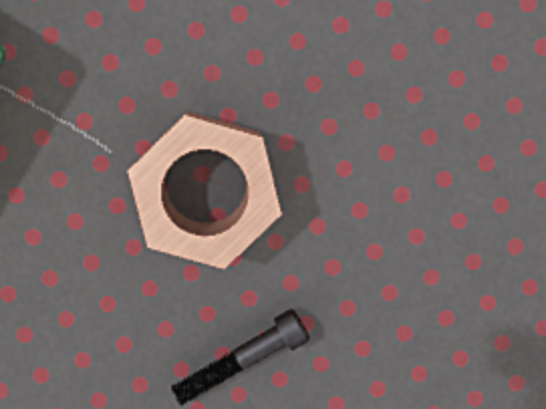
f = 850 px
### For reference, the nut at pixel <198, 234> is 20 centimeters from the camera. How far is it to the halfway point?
10 centimeters.

